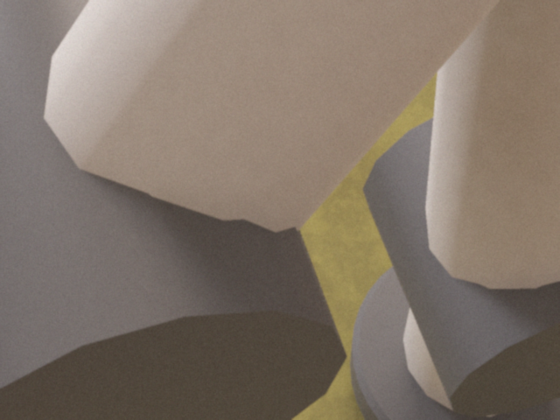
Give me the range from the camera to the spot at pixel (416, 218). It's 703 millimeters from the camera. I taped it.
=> The camera is 703 millimeters from the spot at pixel (416, 218).
